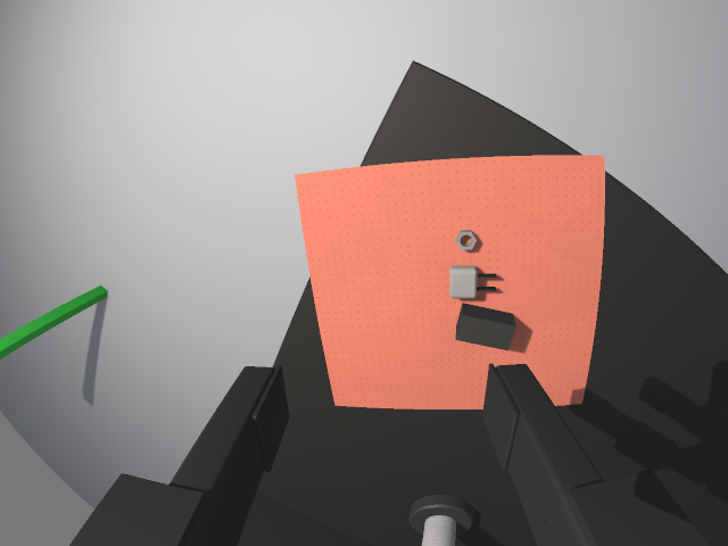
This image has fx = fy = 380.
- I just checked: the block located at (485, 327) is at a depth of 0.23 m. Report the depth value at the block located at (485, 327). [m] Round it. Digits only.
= 0.23
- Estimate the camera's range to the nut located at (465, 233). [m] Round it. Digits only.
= 0.23
